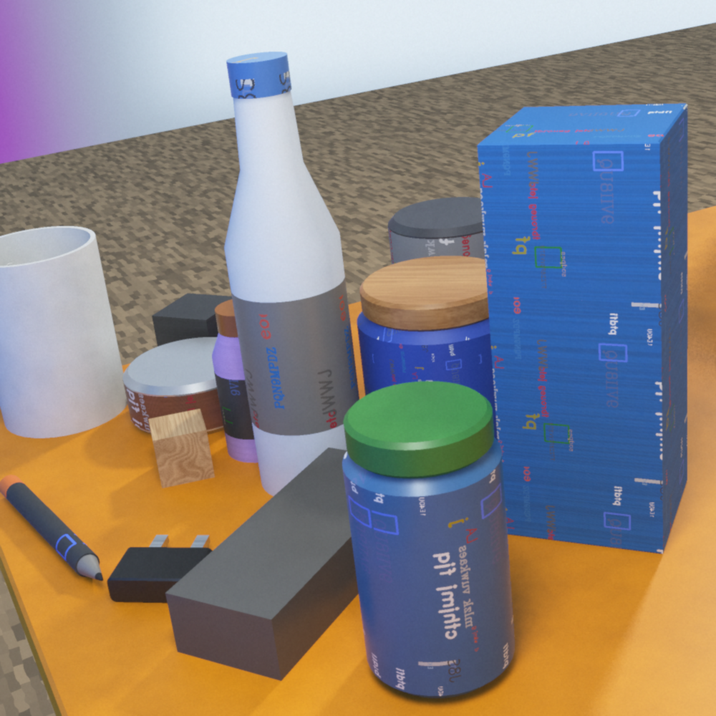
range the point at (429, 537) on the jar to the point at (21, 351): 0.37 m
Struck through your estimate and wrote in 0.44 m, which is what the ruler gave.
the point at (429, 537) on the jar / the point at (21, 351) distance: 0.44 m
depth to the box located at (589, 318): 0.61 m
